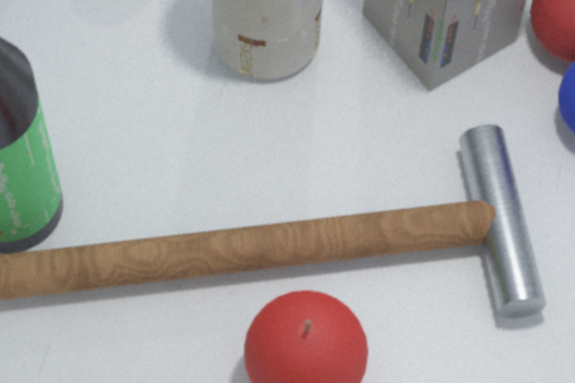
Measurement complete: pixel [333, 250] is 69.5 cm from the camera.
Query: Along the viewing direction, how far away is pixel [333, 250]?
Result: 69.5 cm.
